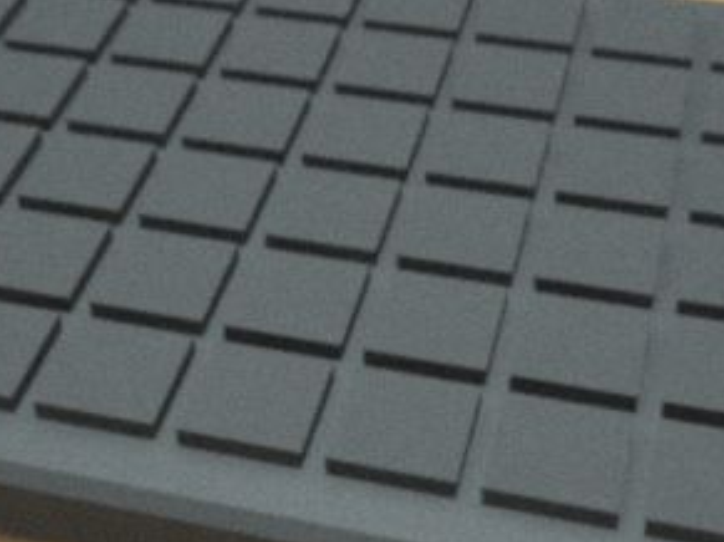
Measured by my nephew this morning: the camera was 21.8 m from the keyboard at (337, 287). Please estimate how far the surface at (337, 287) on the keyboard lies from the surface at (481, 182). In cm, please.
Straight line: 3.1 centimetres.

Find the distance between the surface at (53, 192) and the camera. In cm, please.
23.4 centimetres.

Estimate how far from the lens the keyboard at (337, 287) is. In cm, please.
I think there's been a mix-up: it looks like 21.8 centimetres, not 21.8 m.

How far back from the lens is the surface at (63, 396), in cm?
Somewhere near 20.3 centimetres.

